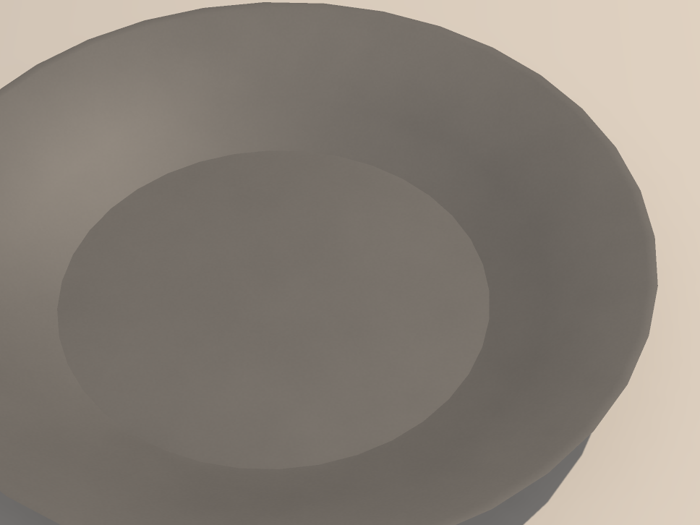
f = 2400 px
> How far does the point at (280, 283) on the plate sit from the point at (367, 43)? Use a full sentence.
The distance from the point at (280, 283) on the plate to the point at (367, 43) is 93 millimeters.
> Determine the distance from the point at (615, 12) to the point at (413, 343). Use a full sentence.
Taking depth into account, the point at (615, 12) and the point at (413, 343) are 164 millimeters apart.
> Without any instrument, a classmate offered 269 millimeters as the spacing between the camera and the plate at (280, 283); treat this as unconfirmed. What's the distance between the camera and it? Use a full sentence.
The plate at (280, 283) is at a depth of 702 millimeters.
